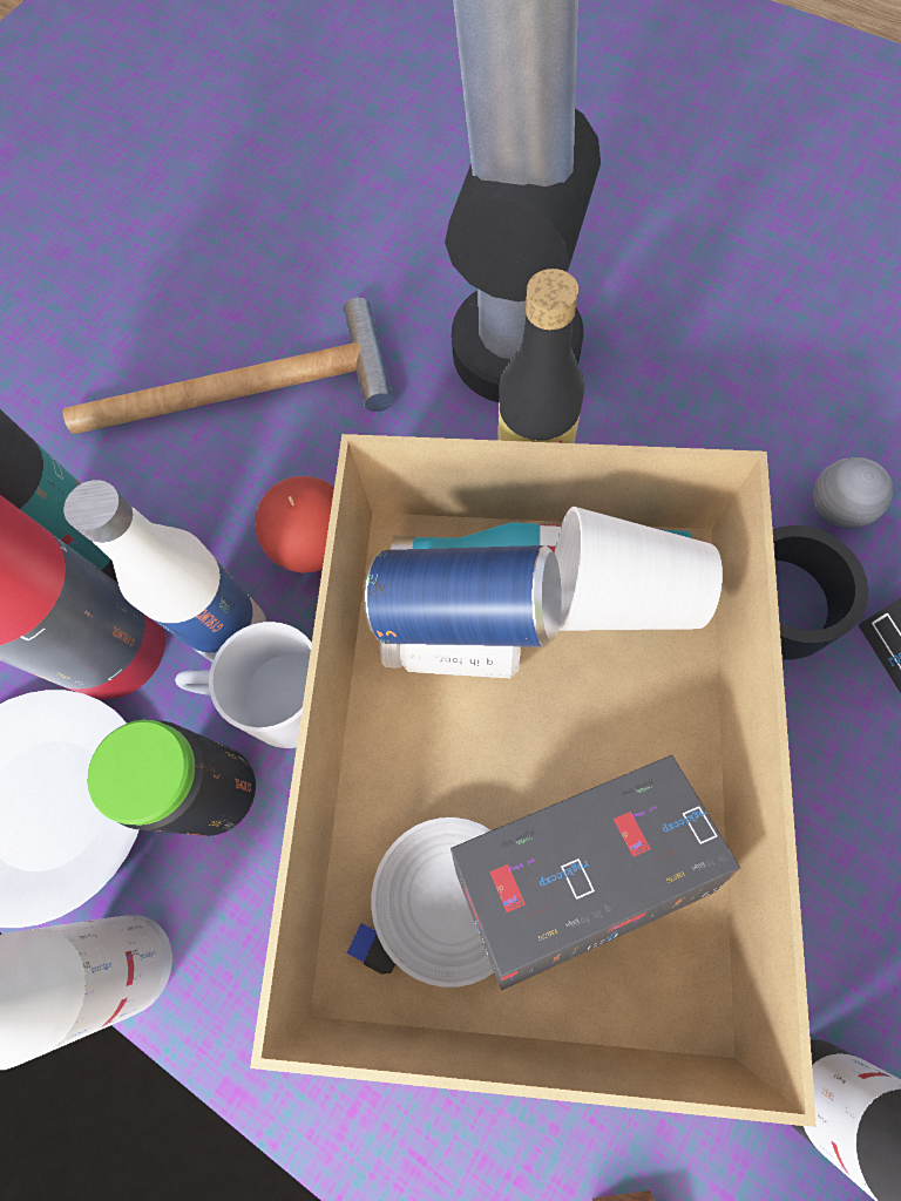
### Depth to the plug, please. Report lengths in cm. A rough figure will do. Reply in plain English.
Approximately 51 cm.

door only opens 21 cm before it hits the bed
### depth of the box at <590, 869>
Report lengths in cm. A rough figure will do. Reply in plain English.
44 cm from the camera.

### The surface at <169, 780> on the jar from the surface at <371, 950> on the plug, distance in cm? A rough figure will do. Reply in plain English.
Straight line: 19 cm.

